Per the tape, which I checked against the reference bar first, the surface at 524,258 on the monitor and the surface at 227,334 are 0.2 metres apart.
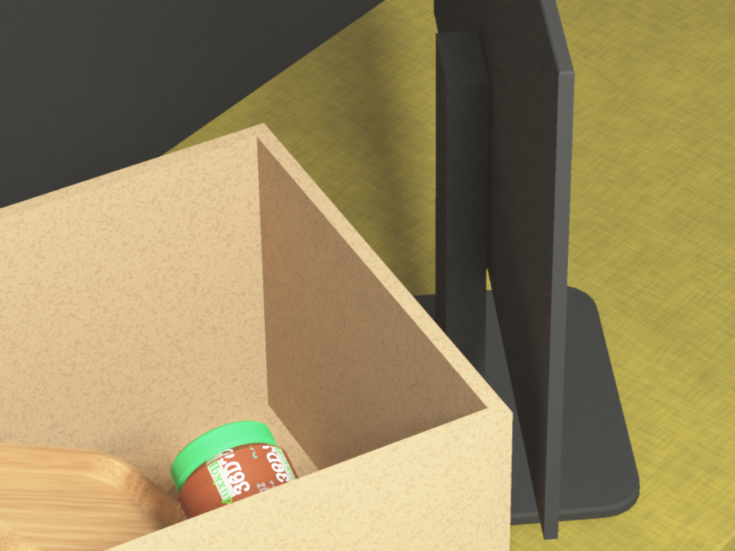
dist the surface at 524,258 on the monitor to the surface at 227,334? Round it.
0.2 metres
